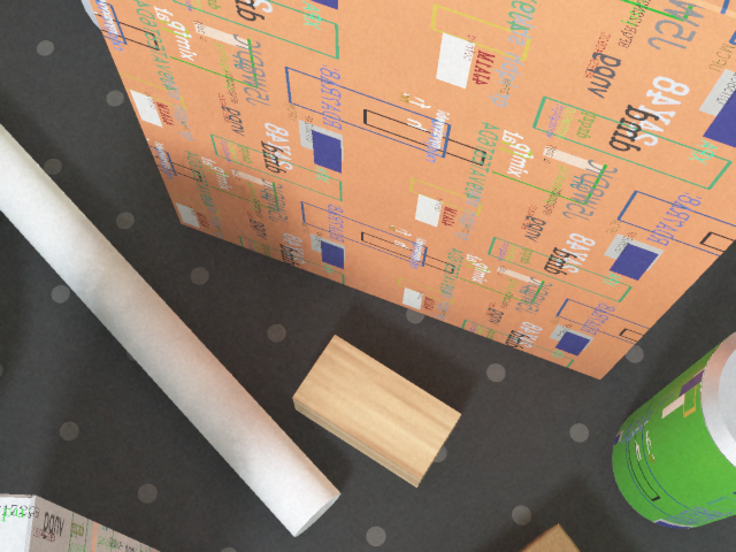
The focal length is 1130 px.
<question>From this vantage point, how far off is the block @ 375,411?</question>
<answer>approximately 17.8 inches</answer>
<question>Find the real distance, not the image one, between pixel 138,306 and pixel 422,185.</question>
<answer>approximately 6.2 inches</answer>
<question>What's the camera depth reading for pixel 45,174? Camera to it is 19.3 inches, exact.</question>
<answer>19.3 inches</answer>
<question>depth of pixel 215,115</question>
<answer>approximately 14.6 inches</answer>
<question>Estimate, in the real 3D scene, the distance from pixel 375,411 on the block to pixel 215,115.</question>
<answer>approximately 5.7 inches</answer>
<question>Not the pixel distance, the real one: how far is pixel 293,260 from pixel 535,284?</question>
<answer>approximately 4.9 inches</answer>
